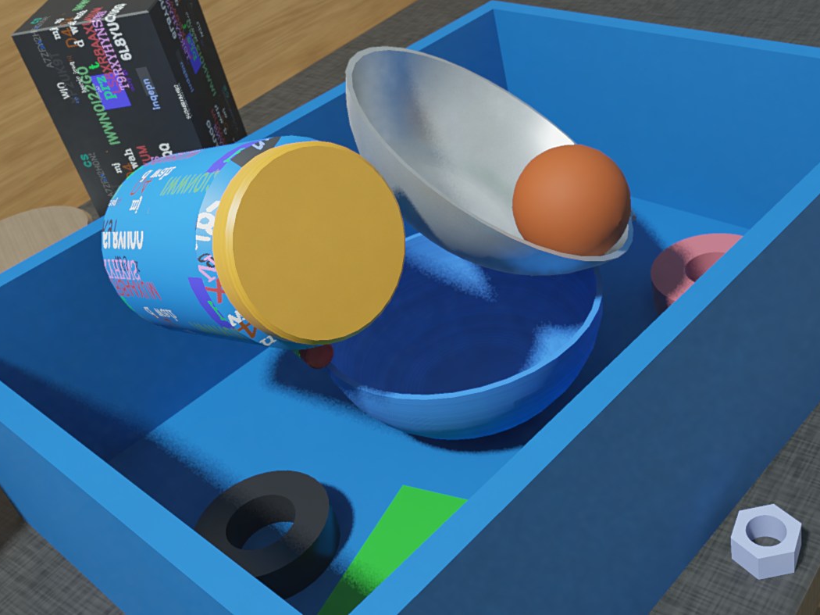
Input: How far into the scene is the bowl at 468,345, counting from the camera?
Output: Maybe 54.3 centimetres.
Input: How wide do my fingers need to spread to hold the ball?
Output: Something like 5.5 centimetres.
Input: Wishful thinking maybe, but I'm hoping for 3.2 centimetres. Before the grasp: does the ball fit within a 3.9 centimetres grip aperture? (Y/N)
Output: N
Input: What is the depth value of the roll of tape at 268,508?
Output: That's 45.9 centimetres.
